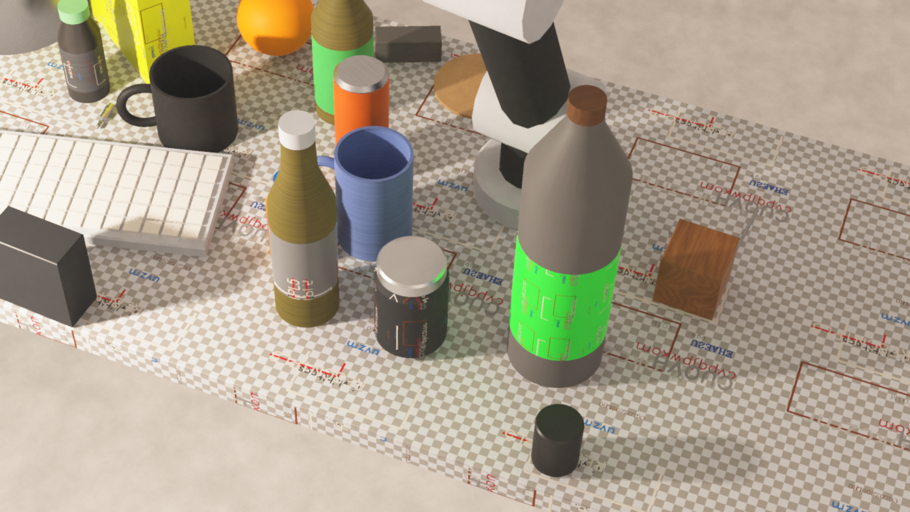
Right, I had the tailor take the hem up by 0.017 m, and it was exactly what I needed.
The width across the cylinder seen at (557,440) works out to 0.04 m.
